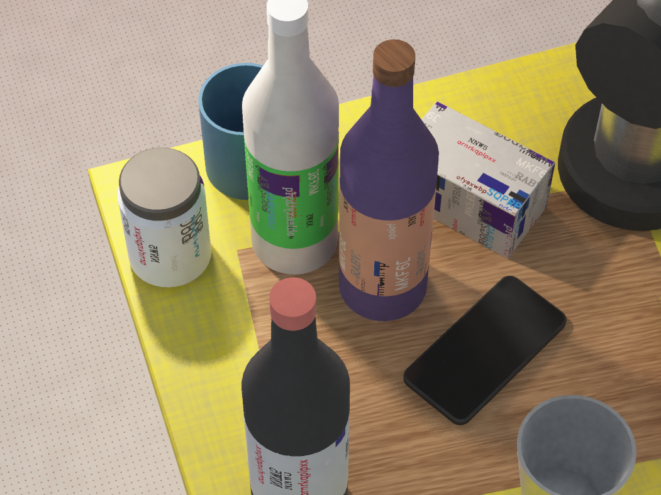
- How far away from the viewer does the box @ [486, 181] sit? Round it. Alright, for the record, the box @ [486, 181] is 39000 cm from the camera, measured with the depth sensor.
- 39000 cm can't be right. It looks like about 140 cm.
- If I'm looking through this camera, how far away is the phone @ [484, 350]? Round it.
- 137 cm
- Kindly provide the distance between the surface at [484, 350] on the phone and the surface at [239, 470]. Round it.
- 23 cm
